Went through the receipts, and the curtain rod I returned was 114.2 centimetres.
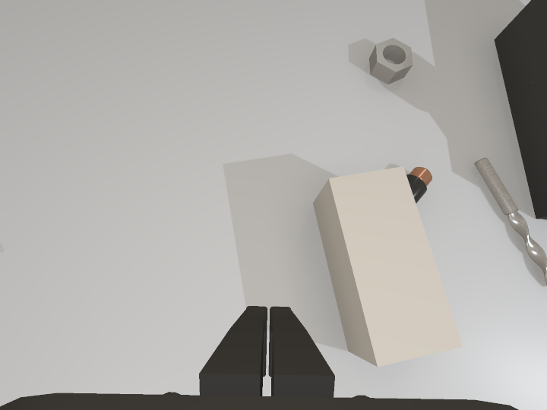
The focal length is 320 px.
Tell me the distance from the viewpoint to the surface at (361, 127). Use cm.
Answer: 27.3 centimetres
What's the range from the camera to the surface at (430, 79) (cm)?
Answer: 29.3 centimetres
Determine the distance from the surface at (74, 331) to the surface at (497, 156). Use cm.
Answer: 35.9 centimetres
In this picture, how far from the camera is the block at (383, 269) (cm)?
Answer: 18.5 centimetres
